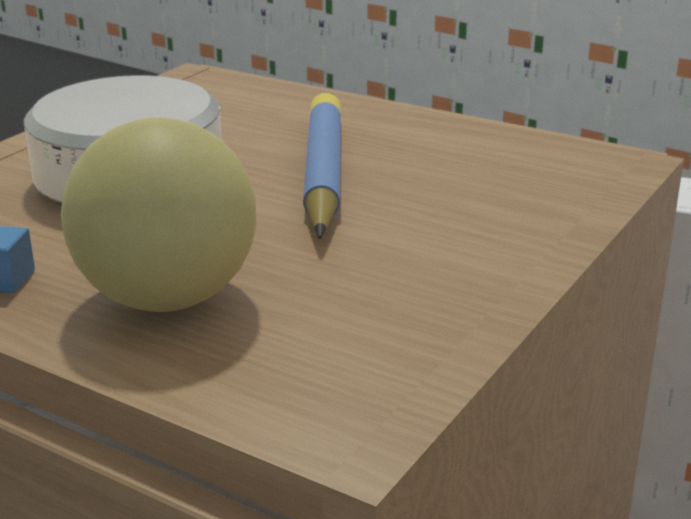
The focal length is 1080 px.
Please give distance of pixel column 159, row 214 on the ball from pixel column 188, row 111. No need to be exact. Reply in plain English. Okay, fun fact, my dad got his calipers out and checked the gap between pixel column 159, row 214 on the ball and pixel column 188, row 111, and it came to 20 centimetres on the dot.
According to the information above, 20 centimetres.
